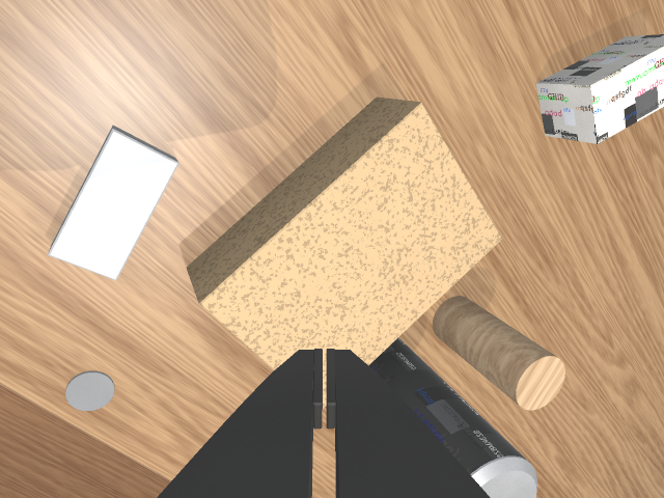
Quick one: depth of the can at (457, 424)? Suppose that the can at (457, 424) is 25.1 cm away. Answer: 25.1 cm.
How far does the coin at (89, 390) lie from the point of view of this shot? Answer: 28 cm.
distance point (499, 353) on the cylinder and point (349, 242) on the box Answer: 12.1 cm.
